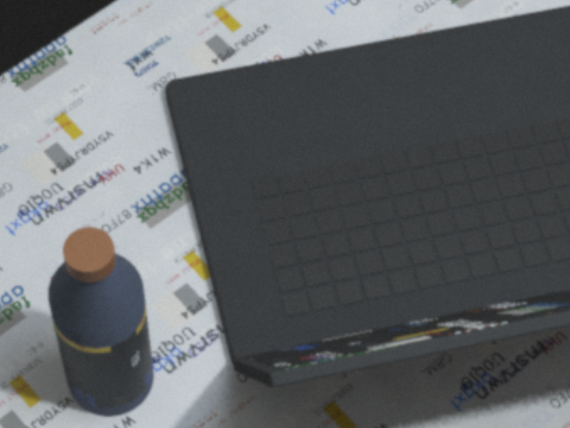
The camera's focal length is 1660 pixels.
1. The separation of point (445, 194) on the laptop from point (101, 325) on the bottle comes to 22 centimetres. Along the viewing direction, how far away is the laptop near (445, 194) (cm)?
The camera is 85.6 centimetres from the laptop near (445, 194).
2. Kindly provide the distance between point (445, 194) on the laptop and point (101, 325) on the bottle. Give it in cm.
From what you told me, 22 centimetres.
